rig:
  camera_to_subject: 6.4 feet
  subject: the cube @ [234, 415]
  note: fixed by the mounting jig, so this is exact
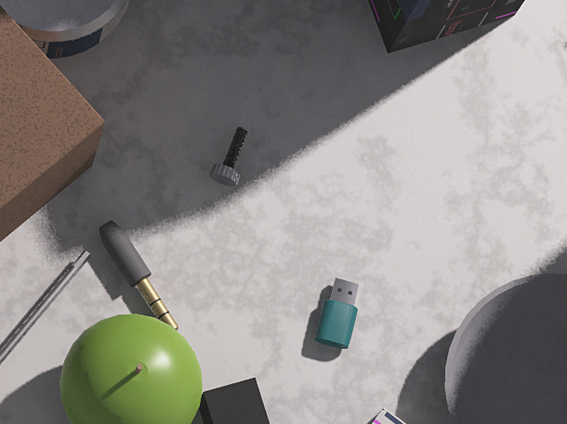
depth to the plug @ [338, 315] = 6.5 feet.
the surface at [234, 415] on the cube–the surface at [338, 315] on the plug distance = 0.3 feet.
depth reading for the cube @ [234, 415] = 6.4 feet.
